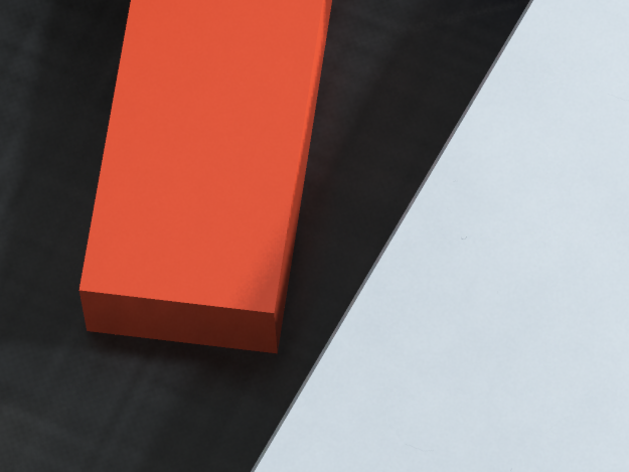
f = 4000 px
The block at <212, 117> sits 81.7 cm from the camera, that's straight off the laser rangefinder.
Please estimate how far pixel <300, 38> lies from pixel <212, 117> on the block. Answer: Roughly 2.5 cm
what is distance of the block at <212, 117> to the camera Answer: 81.7 cm
